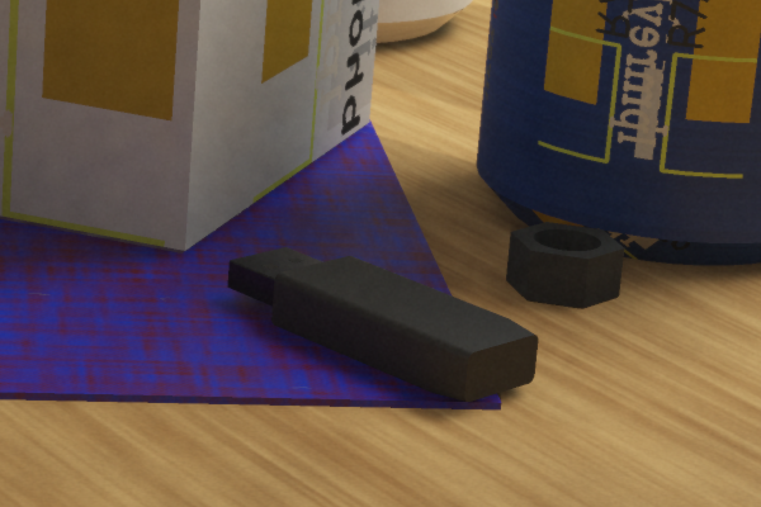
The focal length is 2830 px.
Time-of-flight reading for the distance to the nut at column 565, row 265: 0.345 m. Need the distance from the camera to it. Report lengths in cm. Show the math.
Depth: about 34.5 cm (given)
Answer: 34.5 cm
